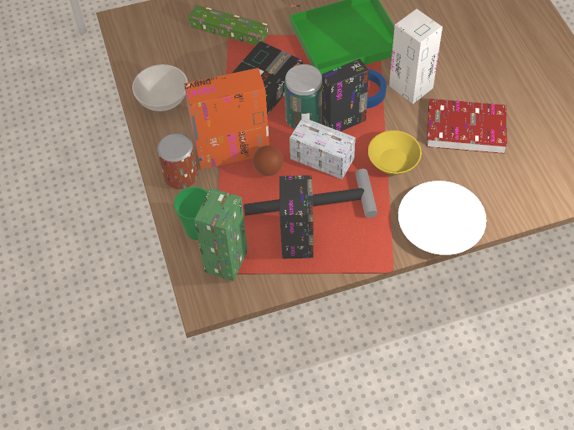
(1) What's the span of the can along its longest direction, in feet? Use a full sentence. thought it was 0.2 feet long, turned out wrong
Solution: The true length of the can, not its pixel size, is 0.4 feet.
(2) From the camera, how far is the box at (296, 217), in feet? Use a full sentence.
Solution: Seen from the camera, the box at (296, 217) lies at a depth of 5.9 feet.
